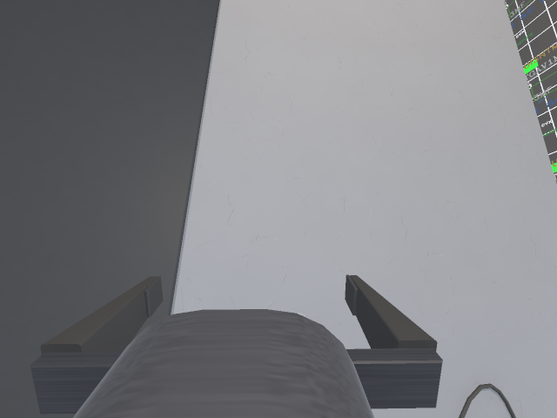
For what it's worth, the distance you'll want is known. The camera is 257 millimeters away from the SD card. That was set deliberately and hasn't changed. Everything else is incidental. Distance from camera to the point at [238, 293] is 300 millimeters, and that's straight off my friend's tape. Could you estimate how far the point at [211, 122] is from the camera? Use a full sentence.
The z-distance from the camera to the point at [211, 122] is 351 millimeters.
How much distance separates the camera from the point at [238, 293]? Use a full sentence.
In camera coordinates, the point at [238, 293] has a depth of 300 millimeters.
